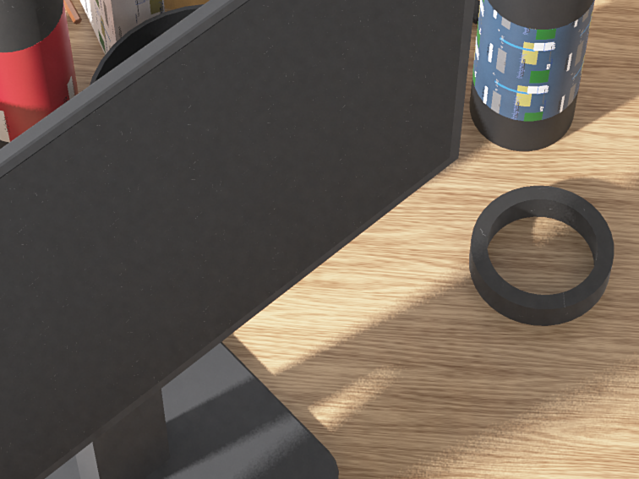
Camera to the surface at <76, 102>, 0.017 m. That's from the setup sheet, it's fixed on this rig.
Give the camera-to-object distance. I think there's been a mix-up: it looks like 1.103 m, not 0.017 m.
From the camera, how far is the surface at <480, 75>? 1.602 m.
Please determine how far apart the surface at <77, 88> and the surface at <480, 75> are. 0.283 m.
